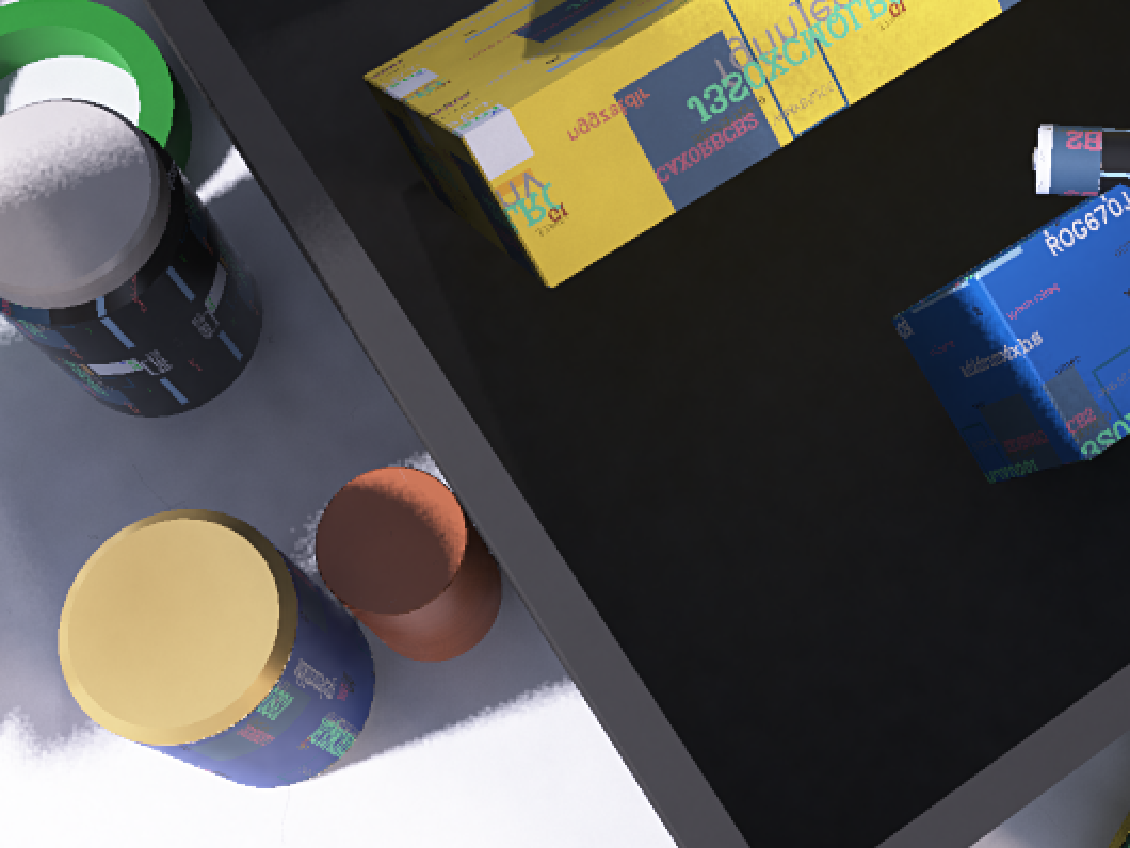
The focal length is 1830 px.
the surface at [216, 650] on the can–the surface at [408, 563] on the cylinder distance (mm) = 67
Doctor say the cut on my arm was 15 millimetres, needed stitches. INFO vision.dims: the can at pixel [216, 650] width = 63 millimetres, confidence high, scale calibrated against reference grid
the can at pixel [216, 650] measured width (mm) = 63
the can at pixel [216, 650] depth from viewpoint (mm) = 504
